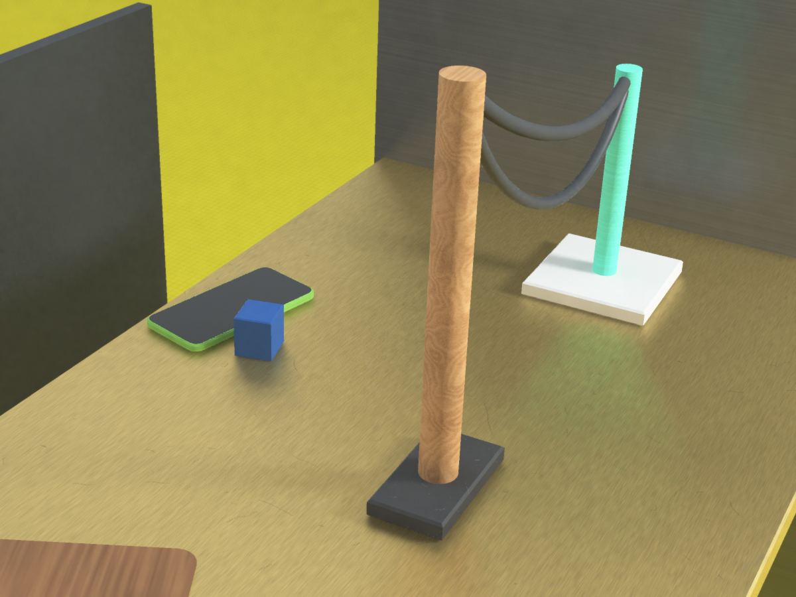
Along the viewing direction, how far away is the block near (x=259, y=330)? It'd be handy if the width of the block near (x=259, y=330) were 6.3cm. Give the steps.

Real size ≈ 4.5 cm
Edges: (233, 326), (283, 334)
Size in the image = sqrt((283 - 233)^2 + (334 - 326)^2) = 51 px
Focal length ≈ 1350 px
Depth = focal length * real size / size in the image = 1350 * 4.5 / 51 = 119.1 cm
